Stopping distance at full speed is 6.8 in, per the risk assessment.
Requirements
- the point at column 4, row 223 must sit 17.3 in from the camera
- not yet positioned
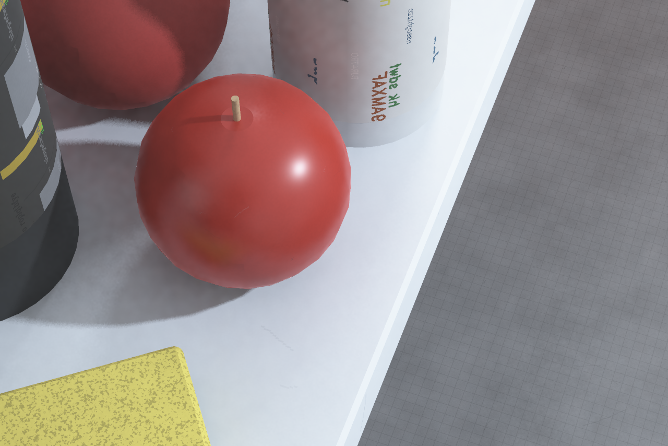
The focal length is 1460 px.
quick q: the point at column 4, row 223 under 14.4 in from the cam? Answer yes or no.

no

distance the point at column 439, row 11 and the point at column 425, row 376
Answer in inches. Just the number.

37.4

